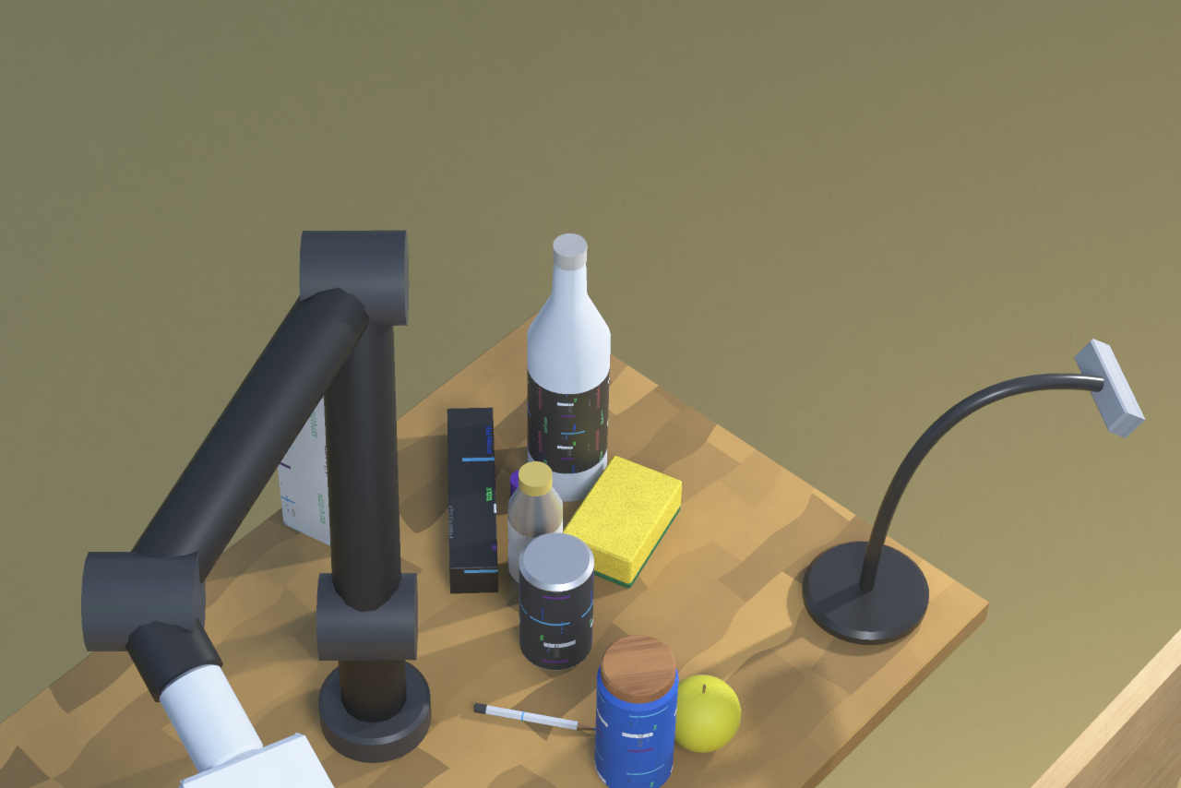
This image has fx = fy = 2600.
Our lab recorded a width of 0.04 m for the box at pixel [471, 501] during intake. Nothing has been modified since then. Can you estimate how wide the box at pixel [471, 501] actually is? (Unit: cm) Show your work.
Physical size = 4.0 cm (given)
No estimate is needed, so the answer is 4.0 cm.
